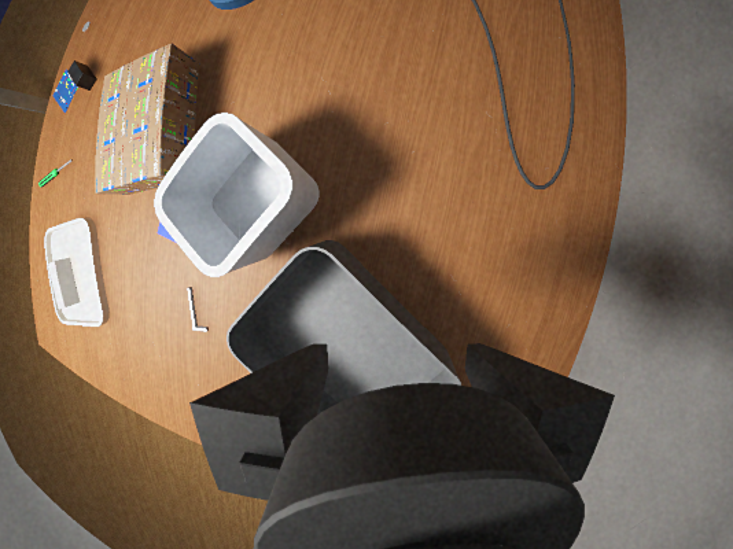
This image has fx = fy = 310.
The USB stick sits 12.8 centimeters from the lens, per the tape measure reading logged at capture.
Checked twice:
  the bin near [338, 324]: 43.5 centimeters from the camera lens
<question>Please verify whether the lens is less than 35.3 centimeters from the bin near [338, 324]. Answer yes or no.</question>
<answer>no</answer>
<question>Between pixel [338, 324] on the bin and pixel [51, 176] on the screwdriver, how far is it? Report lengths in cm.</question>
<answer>72.3</answer>
